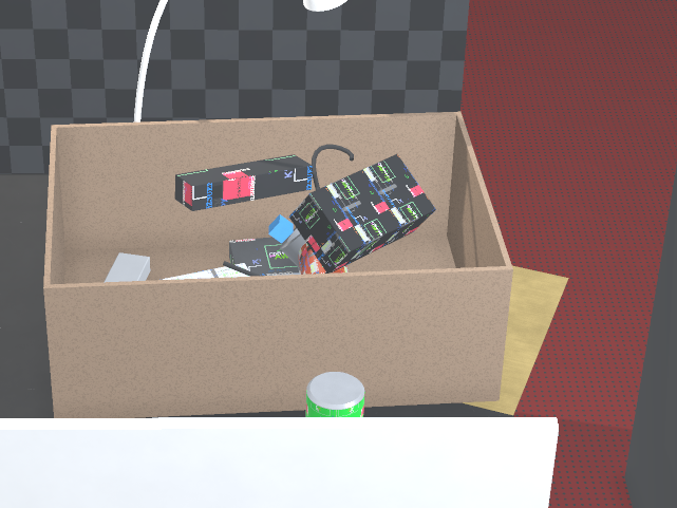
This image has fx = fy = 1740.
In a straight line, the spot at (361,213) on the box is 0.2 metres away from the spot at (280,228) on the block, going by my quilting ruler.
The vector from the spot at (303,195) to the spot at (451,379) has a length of 0.4 metres.
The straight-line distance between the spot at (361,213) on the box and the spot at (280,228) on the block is 0.2 metres.
